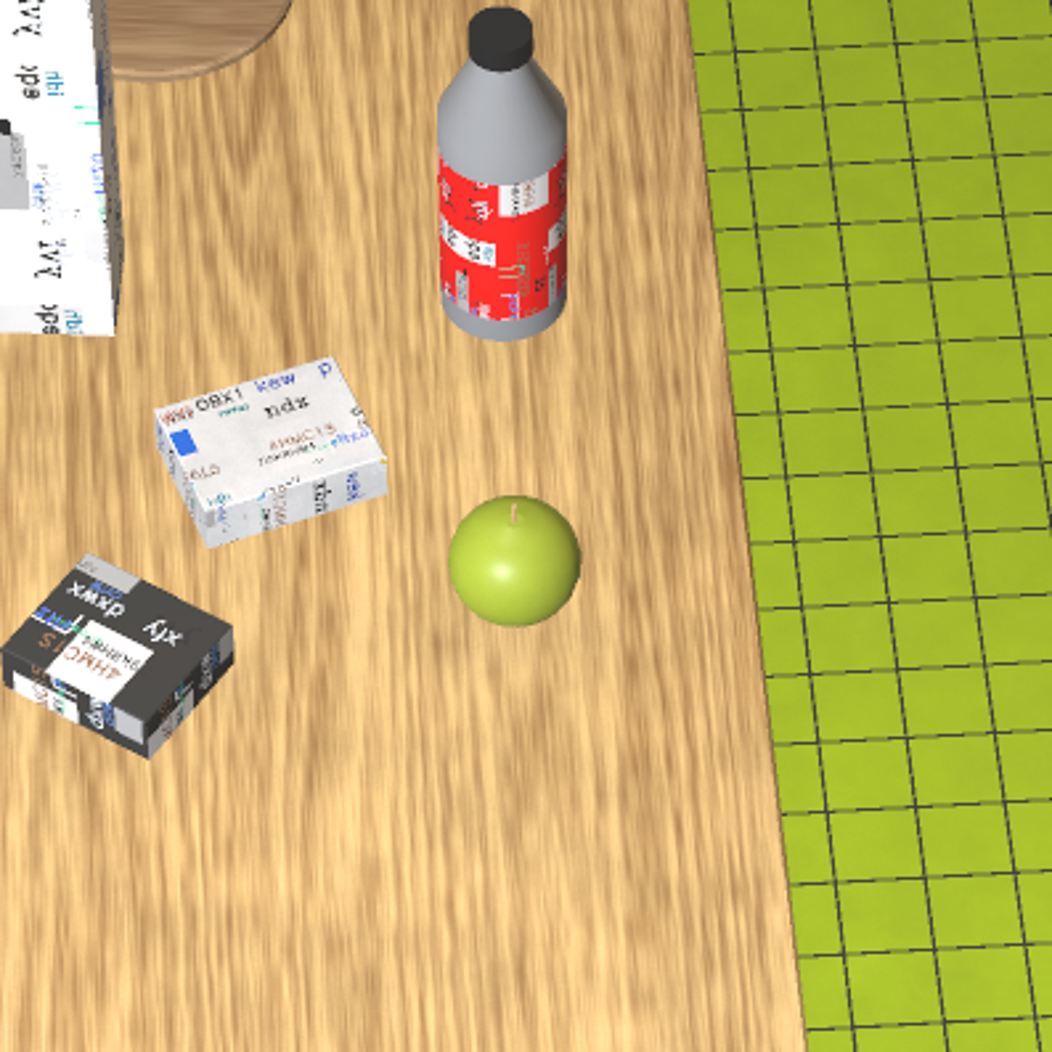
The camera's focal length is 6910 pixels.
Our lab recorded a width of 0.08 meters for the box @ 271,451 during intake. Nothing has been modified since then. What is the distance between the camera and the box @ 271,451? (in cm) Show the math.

Real span ≈ 8.0 cm (given)
Opposite edges: (176, 480), (366, 422)
Apparent span = √((366 − 176)² + (480 − 422)²) = 199 px
Distance from the camera = focal length × real span / apparent span = 6910 × 8.0 / 199 = 277.8 cm
